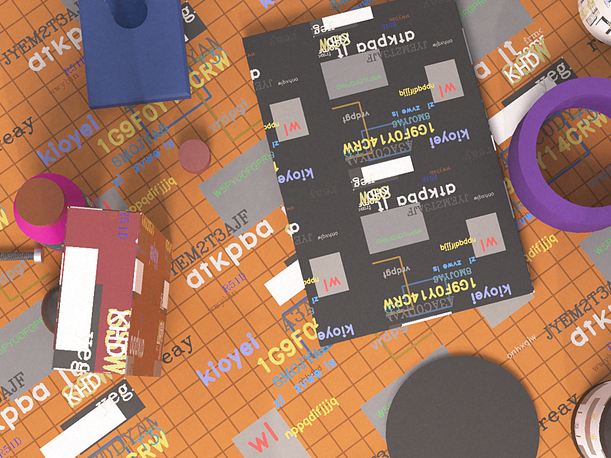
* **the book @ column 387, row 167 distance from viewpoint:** 0.96 metres
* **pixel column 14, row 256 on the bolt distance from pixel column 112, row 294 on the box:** 0.207 metres
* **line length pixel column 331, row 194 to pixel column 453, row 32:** 0.141 metres
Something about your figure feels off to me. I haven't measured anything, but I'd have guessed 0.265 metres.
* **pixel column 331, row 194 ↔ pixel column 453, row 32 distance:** 0.141 metres
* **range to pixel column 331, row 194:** 0.958 metres
